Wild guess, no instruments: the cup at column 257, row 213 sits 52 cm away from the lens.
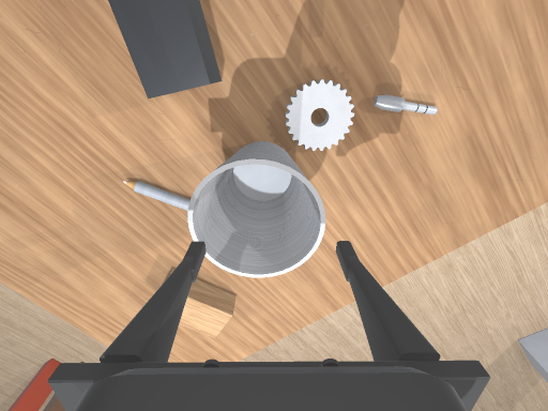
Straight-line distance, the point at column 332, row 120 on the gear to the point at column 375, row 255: 16 cm.
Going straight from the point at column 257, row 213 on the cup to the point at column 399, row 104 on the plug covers 14.8 cm.
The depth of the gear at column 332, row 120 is 21.5 cm.
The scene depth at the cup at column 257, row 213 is 23.9 cm.
